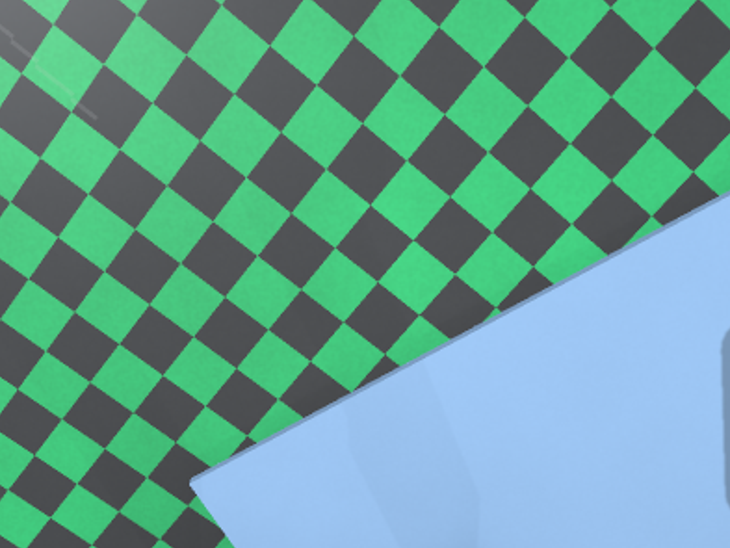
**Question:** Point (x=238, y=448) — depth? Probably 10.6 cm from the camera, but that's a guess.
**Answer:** around 11.9 cm

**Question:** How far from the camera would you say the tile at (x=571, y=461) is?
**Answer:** around 11.8 cm

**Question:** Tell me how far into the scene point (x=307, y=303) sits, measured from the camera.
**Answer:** around 11.2 cm

